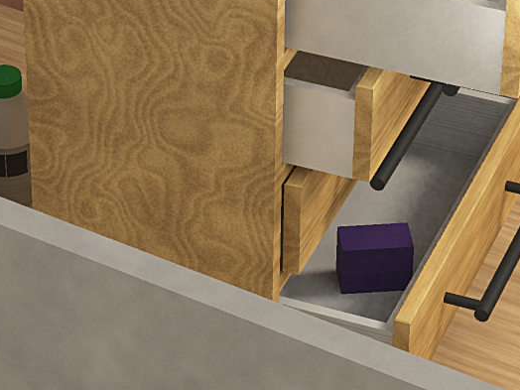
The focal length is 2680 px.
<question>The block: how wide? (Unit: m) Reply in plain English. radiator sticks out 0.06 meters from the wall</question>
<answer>About 0.06 m.</answer>
